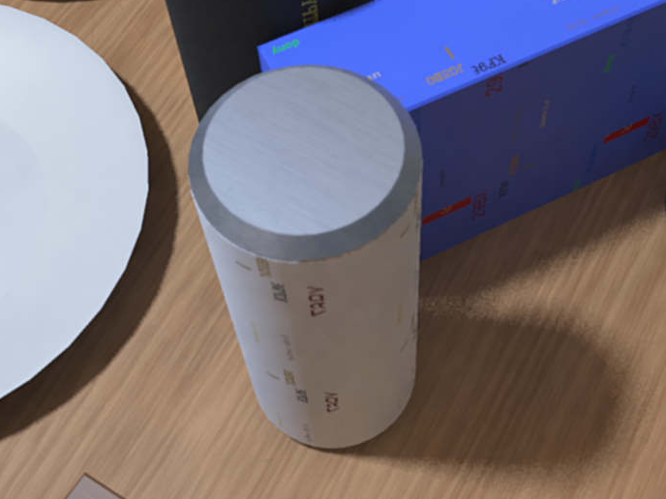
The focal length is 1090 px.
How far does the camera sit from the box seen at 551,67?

Its depth is about 12.3 inches.

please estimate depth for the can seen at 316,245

9.2 inches.

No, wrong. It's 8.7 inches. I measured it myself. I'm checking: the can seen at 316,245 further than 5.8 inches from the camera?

yep

